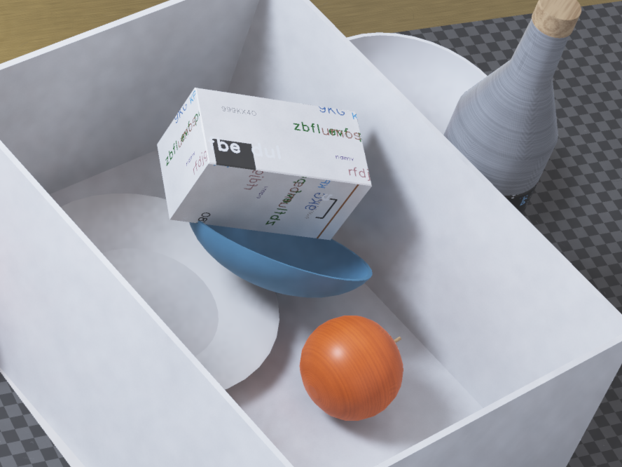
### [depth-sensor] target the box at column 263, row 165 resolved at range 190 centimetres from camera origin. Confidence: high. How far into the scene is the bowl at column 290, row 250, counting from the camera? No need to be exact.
203 centimetres.

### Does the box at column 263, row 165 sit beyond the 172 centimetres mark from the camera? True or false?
True.

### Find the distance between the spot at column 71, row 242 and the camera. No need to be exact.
179 centimetres.

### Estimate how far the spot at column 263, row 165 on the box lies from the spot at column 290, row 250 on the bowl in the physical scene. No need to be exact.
14 centimetres.

